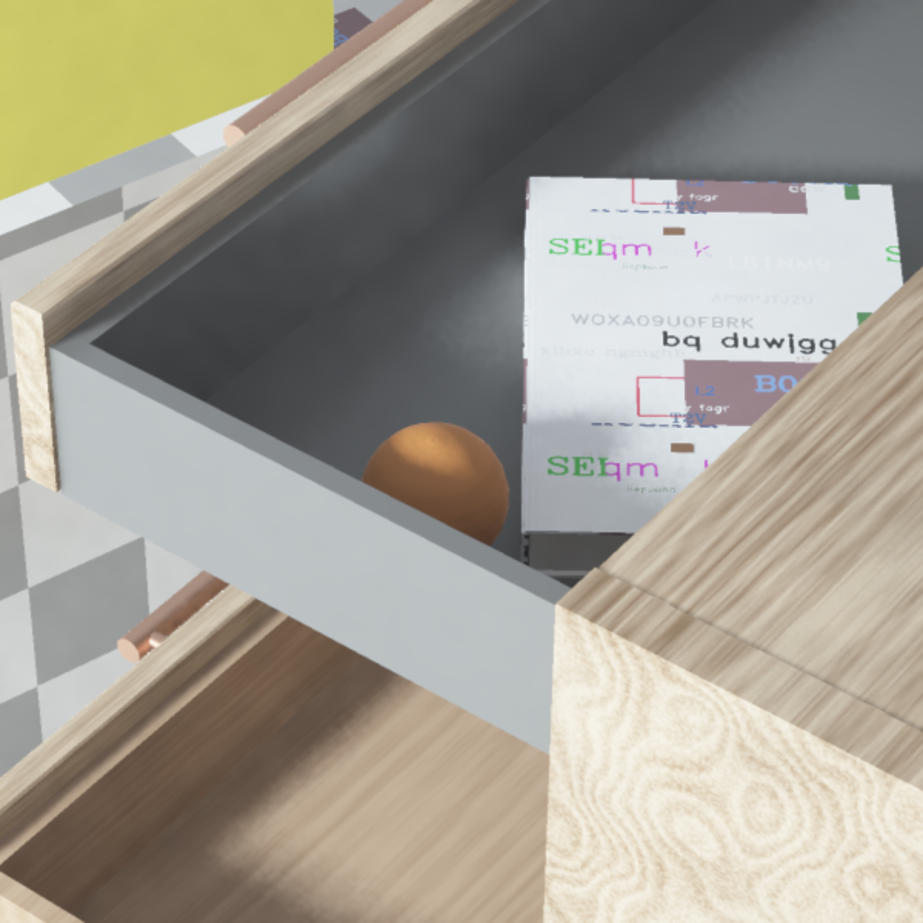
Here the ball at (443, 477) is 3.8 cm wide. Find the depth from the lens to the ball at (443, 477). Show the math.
Real span = 3.8 cm (your figure)
Opposite edges: (385, 441), (506, 502)
Apparent span = √((506 − 385)² + (502 − 441)²) = 136 px
Focal length ≈ 3510 px
Distance = focal length × real span / apparent span = 3510 × 3.8 / 136 = 98.1 cm
